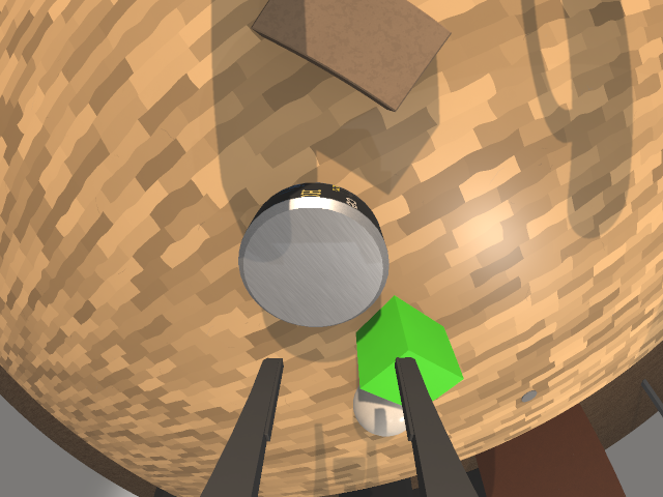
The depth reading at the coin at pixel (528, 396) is 0.289 meters.
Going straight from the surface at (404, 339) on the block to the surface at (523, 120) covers 0.156 meters.
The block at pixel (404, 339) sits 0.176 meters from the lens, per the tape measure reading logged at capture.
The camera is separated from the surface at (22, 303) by 0.234 meters.
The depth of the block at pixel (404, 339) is 0.176 meters.
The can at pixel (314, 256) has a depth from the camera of 0.161 meters.
